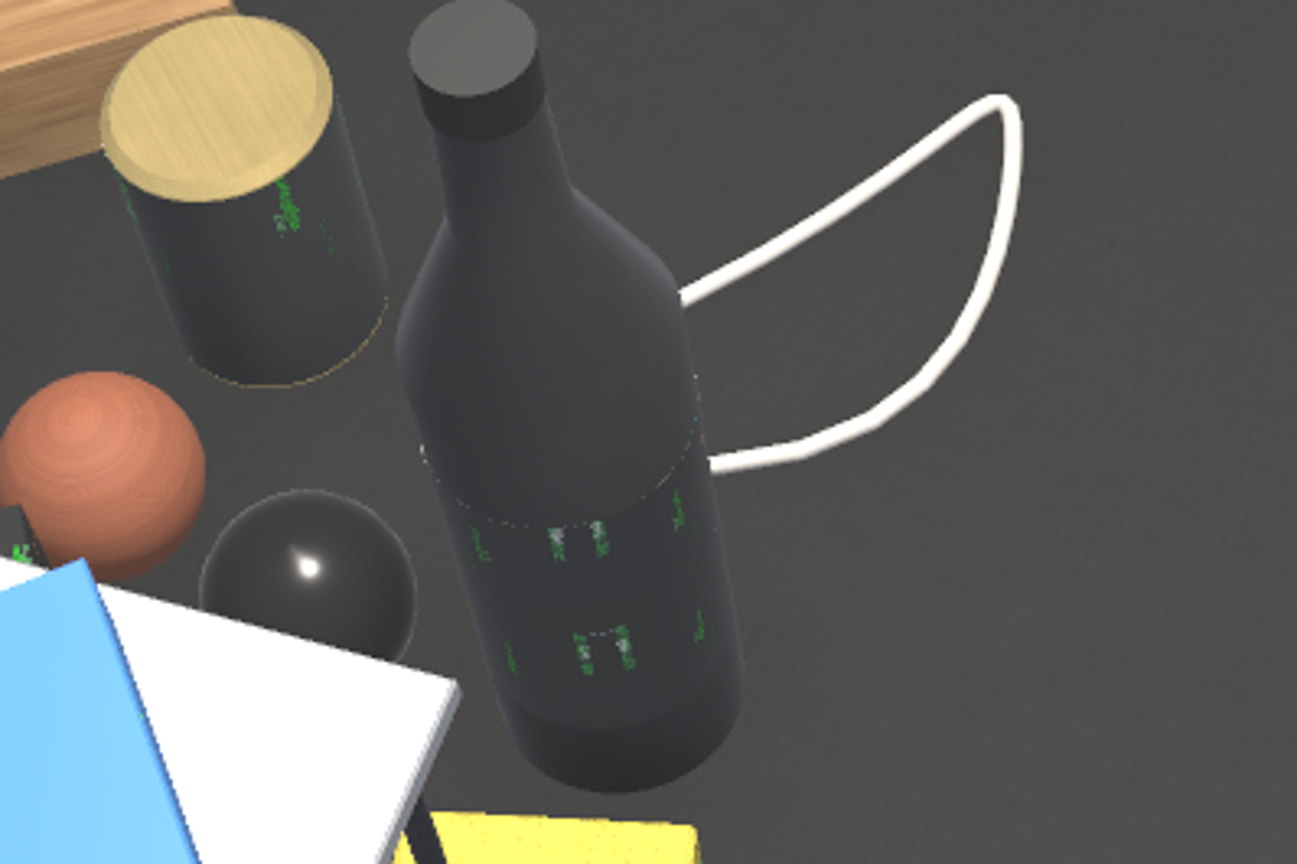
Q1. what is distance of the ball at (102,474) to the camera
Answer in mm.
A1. 1015 millimeters

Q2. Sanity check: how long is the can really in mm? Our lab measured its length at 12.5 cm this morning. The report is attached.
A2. 125 millimeters

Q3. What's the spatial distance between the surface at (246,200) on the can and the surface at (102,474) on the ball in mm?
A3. 95 millimeters

